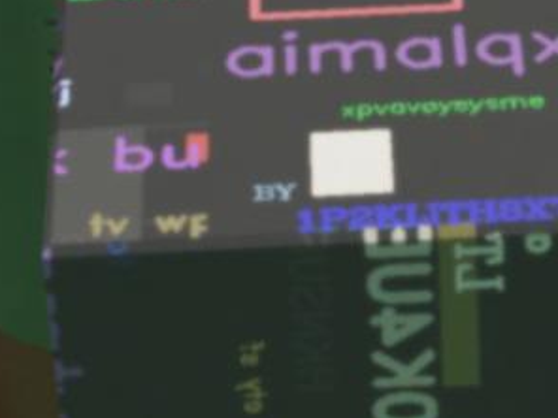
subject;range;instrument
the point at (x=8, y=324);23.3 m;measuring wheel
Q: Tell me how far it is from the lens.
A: 23.3 m can't be right. It looks like about 23.3 inches.
